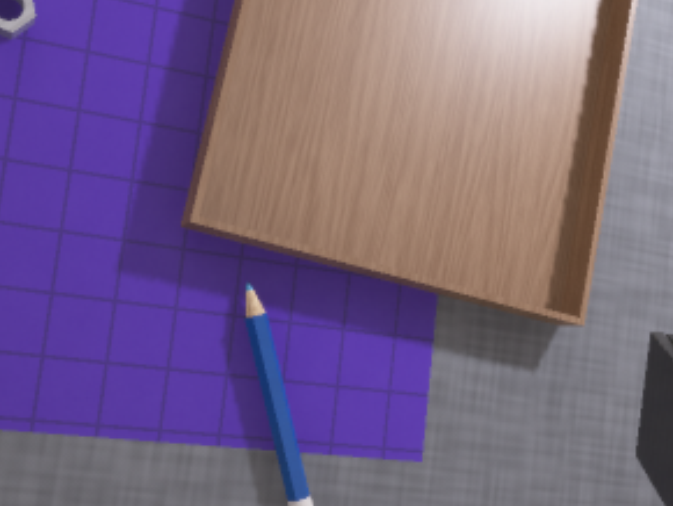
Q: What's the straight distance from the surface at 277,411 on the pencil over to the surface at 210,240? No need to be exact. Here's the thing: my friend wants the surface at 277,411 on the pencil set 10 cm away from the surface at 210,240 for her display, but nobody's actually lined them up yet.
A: Just about 8 cm.
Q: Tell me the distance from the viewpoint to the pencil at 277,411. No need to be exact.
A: 39 cm from the camera.
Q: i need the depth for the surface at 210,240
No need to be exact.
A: I'd say 40 cm.
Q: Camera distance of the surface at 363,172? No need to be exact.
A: Looks like 42 cm.
